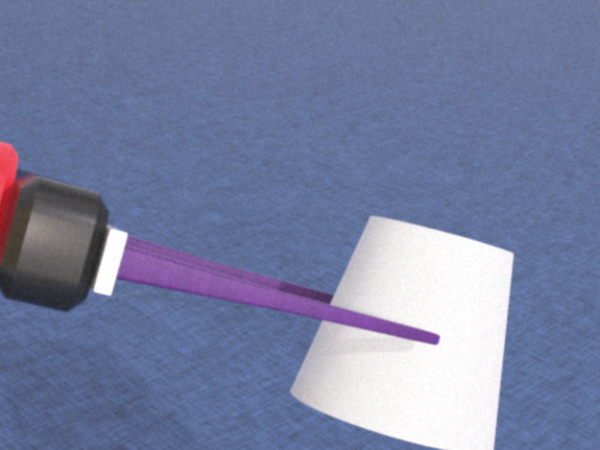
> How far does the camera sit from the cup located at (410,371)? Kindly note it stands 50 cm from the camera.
50 cm
